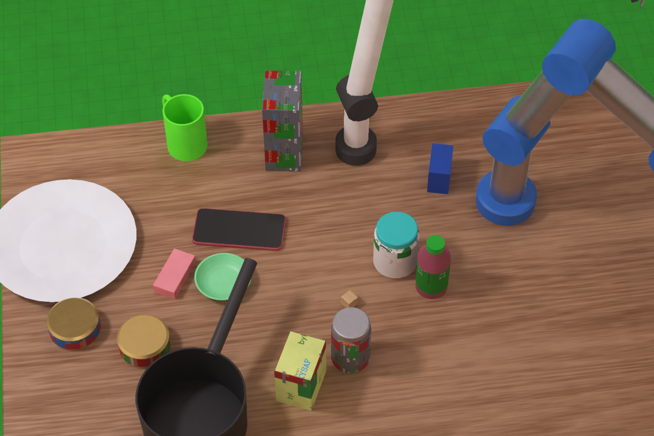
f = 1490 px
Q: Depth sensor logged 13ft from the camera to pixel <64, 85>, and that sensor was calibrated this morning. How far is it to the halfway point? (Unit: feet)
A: 6.5ft
